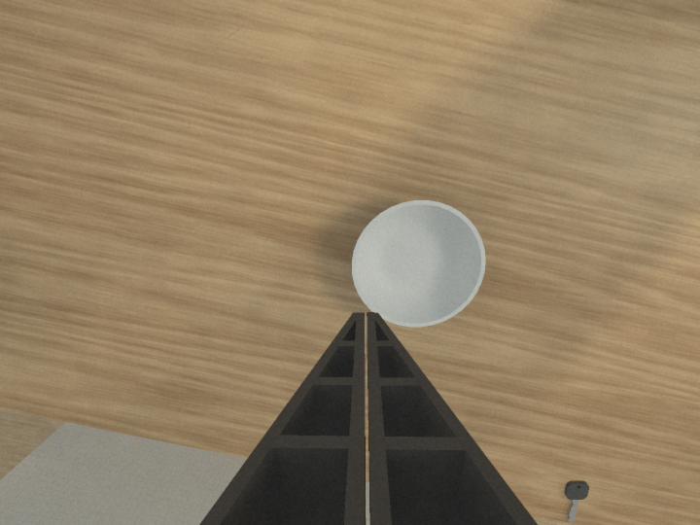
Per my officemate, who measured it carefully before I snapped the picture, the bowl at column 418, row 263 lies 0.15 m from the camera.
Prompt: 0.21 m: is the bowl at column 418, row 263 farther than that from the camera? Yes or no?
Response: No

